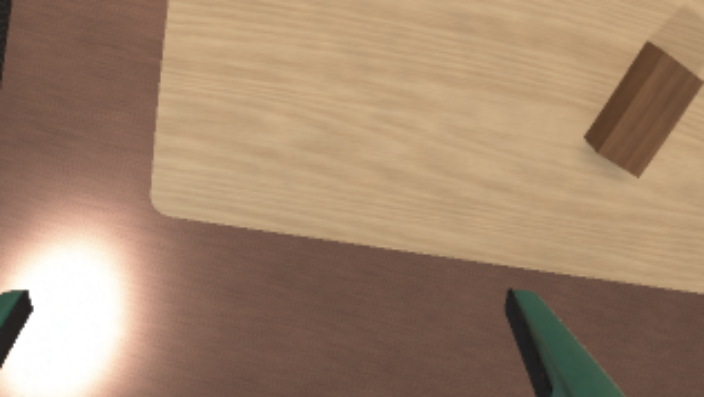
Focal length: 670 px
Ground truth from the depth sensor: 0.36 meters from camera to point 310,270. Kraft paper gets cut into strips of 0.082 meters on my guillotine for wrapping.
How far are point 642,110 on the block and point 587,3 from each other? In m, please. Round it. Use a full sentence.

A straight line from point 642,110 on the block to point 587,3 would be 0.06 meters long.

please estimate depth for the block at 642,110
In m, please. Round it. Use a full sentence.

The distance from the camera to the block at 642,110 is 0.31 meters.

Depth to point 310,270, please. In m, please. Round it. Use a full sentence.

The distance between the lens and point 310,270 is 0.36 meters.

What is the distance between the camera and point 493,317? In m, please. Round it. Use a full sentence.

Point 493,317 has a depth from the camera of 0.39 meters.

